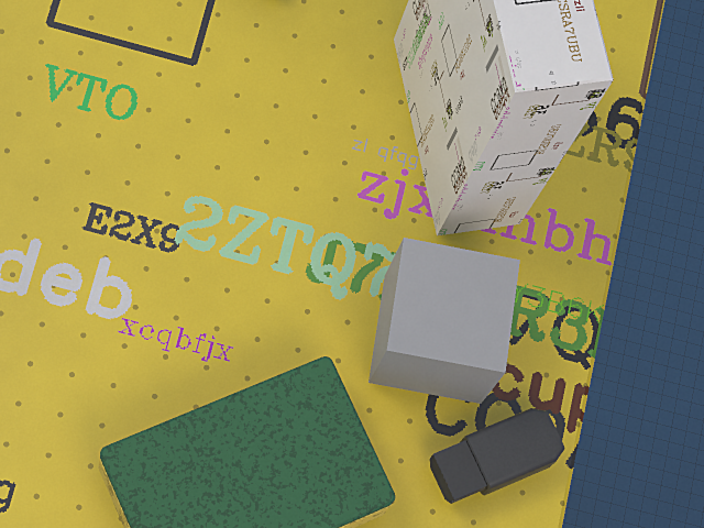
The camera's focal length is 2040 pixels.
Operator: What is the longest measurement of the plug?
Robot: ~2.1 inches
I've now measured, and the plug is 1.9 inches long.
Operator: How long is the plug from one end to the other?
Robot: 1.9 inches
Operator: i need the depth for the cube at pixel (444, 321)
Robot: ~29 inches
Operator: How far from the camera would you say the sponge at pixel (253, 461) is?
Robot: ~28.7 inches
